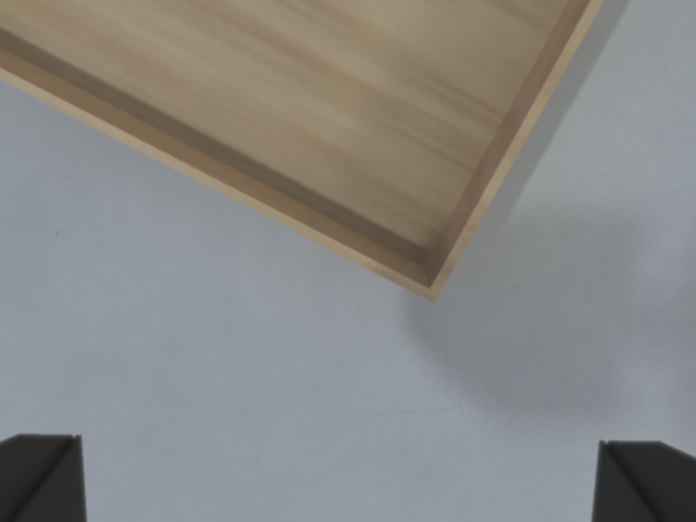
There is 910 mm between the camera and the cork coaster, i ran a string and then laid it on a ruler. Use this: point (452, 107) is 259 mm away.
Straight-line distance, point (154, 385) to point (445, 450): 113 mm.
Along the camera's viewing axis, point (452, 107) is 259 mm out.
